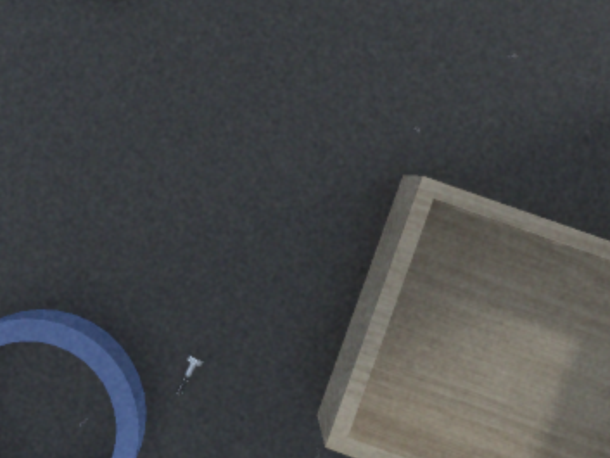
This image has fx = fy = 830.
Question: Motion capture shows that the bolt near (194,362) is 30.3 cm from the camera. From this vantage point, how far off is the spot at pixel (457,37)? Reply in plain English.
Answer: The camera is 30.6 cm from the spot at pixel (457,37).

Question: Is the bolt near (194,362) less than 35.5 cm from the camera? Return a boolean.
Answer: True

